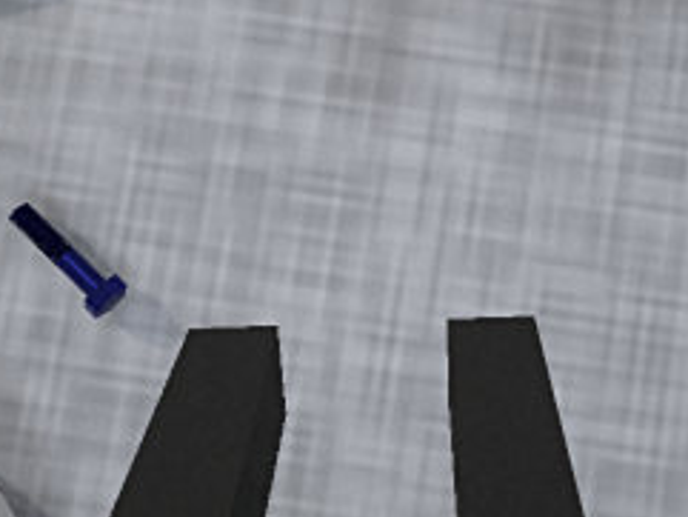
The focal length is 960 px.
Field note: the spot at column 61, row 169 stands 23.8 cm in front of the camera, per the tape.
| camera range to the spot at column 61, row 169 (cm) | 23.8 |
